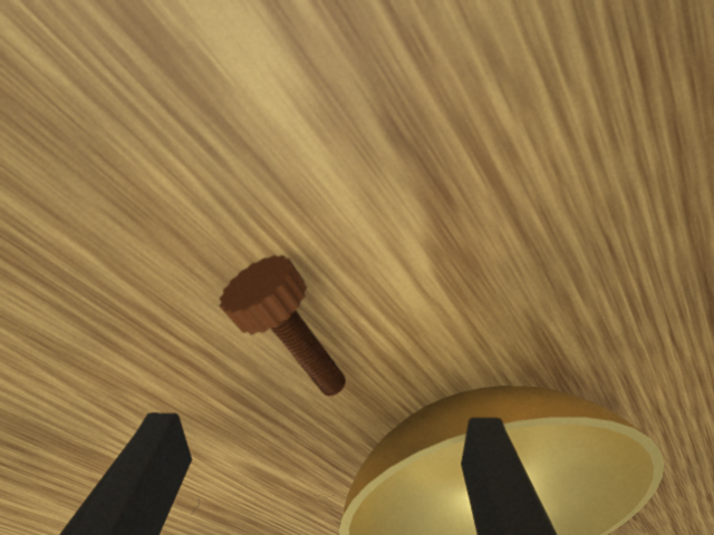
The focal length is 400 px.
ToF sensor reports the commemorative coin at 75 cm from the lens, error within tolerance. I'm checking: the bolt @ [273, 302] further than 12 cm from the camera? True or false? false
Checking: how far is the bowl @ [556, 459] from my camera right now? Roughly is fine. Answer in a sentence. The distance between the lens and the bowl @ [556, 459] is 15 cm.
